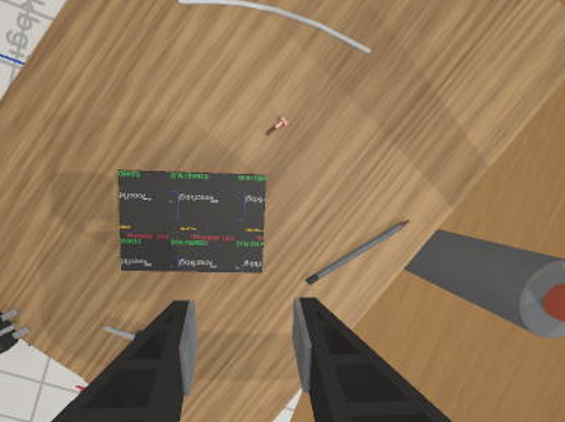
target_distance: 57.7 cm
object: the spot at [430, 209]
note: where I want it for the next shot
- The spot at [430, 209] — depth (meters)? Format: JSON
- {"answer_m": 0.463}
